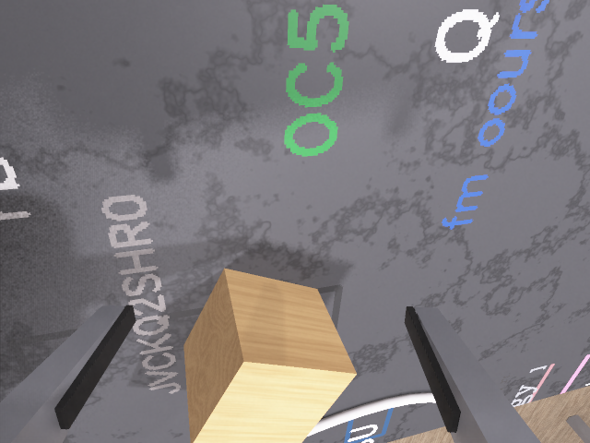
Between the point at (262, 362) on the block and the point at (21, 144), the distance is 96 mm.
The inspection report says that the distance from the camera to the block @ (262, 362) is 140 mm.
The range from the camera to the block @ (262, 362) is 140 mm.
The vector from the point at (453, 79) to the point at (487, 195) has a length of 66 mm.
